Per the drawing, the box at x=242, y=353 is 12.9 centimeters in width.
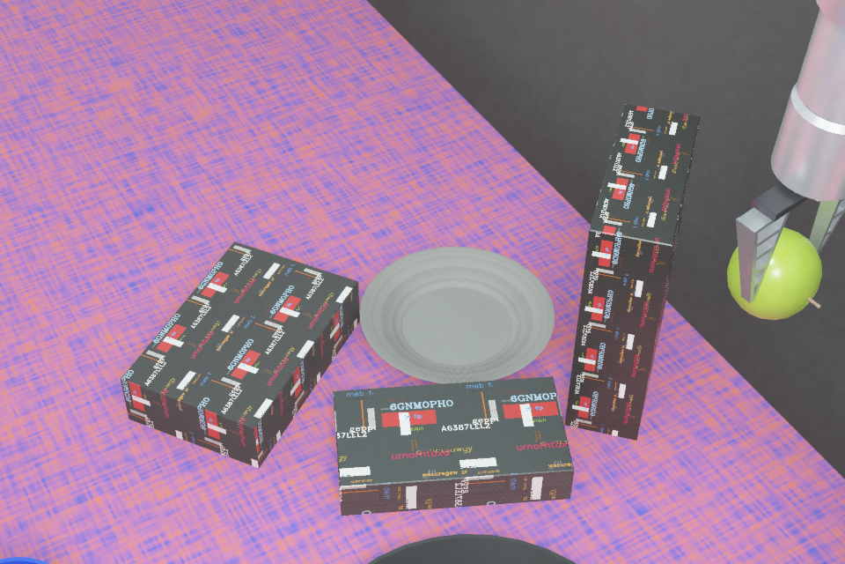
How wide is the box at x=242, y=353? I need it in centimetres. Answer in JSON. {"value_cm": 12.9}
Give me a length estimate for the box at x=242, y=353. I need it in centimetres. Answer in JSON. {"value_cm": 18.4}
